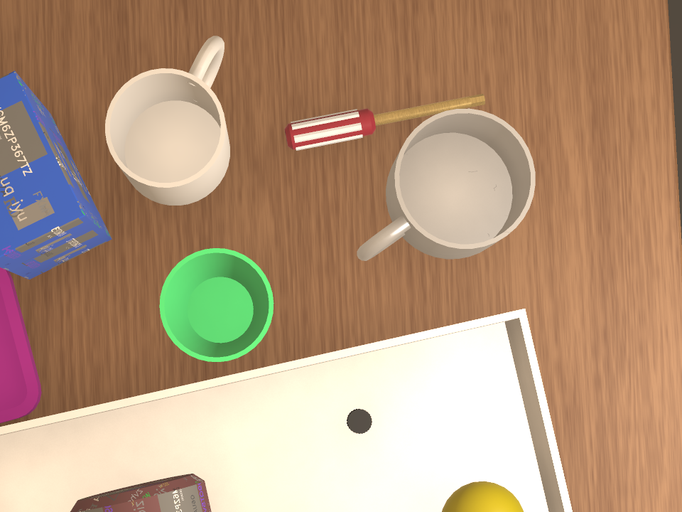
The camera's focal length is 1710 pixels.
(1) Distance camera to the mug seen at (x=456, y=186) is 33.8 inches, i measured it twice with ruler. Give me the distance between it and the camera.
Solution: The depth is 33.8 inches.
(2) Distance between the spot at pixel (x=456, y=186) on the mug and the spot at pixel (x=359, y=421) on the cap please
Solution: Straight line: 5 inches.
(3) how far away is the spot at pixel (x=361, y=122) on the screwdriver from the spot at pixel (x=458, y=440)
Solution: 6.5 inches
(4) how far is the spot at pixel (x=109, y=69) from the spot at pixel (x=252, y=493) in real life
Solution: I get 8.8 inches.
